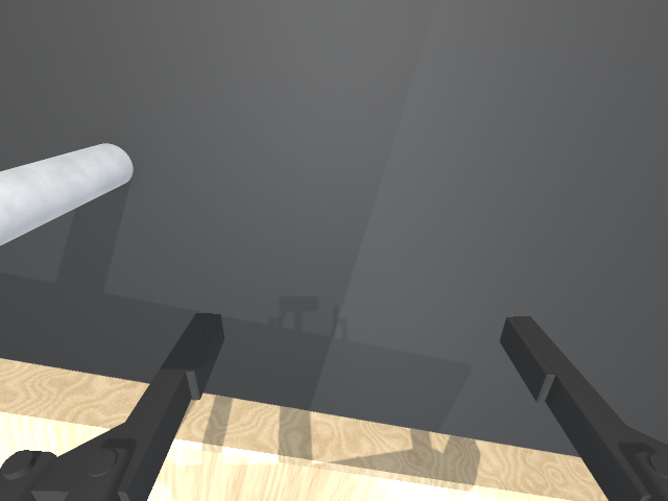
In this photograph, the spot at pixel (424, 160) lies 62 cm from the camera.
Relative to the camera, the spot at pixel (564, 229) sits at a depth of 68 cm.
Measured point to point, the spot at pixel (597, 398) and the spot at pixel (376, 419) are 92 cm apart.
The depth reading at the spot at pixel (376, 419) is 89 cm.
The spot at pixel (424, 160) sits 62 cm from the camera.
